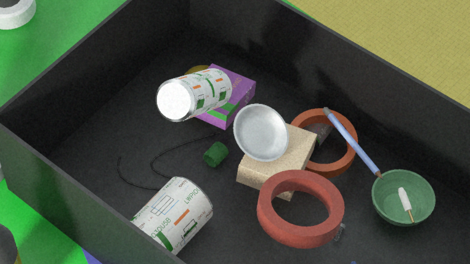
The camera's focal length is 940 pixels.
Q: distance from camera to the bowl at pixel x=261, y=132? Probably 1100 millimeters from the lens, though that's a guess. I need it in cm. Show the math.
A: Physical span ≈ 7.9 cm
Edges: (239, 111), (282, 154)
Apparent span = √((282 - 239)² + (154 - 111)²) = 61 px
Depth = focal length · physical span / apparent span = 940 · 7.9 / 61 = 121.7 cm
